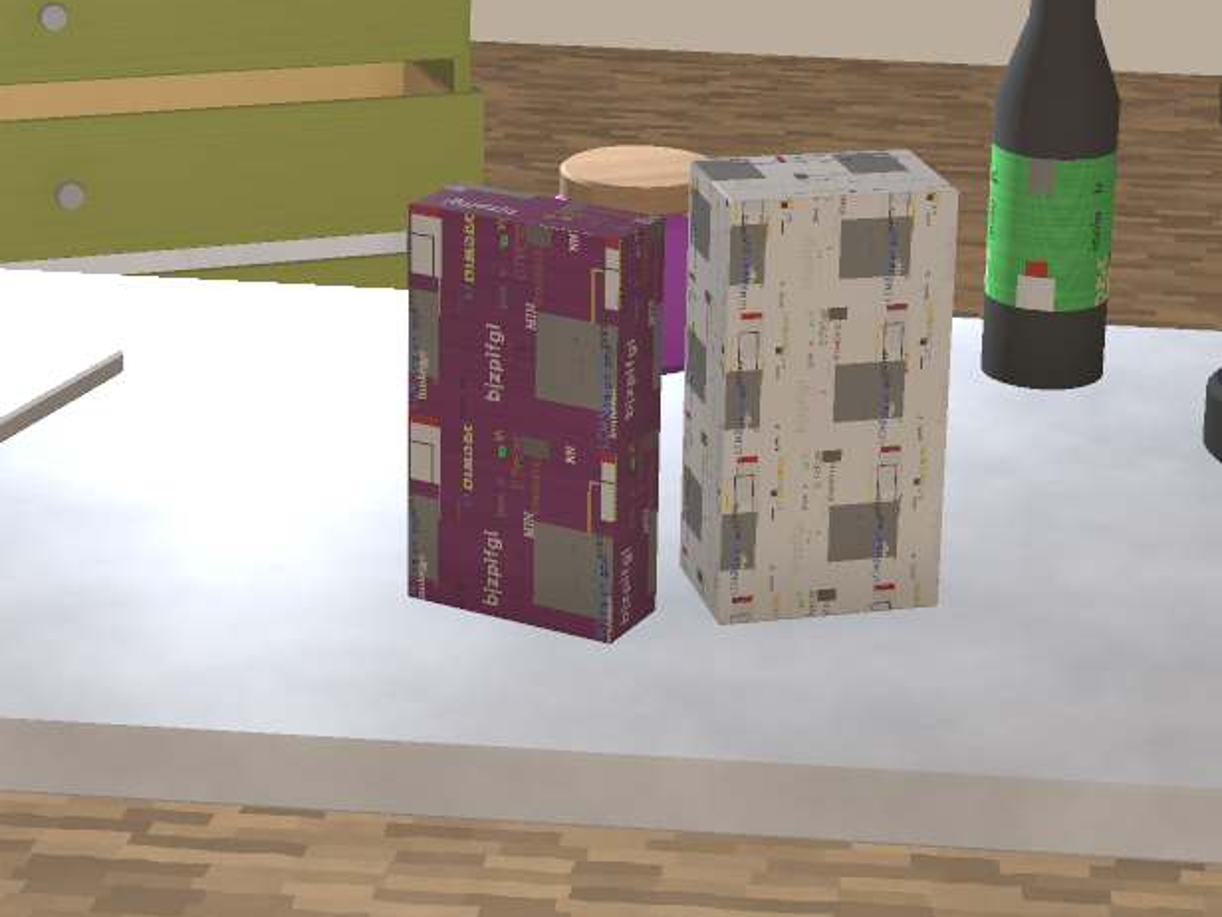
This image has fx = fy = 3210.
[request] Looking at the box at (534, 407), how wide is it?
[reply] 0.1 meters.
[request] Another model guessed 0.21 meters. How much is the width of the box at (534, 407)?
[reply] 0.1 meters.
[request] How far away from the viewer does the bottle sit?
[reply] 1.52 meters.
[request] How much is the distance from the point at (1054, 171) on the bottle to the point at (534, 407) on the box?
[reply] 0.37 meters.
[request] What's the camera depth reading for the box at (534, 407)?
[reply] 1.24 meters.
